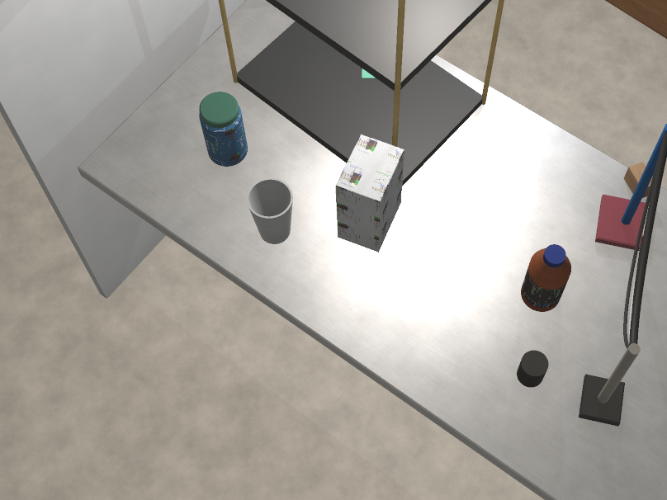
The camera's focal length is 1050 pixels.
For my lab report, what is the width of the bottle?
6 cm or so.
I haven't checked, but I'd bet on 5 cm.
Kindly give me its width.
Somewhere near 6 cm.
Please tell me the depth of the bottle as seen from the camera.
The depth is 147 cm.
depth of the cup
That's 159 cm.
